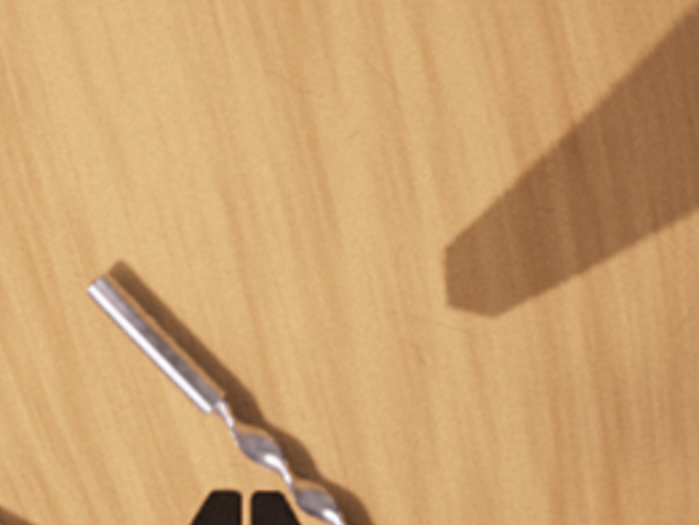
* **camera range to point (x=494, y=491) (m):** 0.179
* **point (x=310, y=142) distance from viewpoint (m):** 0.163
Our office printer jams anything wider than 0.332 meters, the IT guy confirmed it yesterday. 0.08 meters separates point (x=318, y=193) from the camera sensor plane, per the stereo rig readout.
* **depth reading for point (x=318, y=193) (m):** 0.08
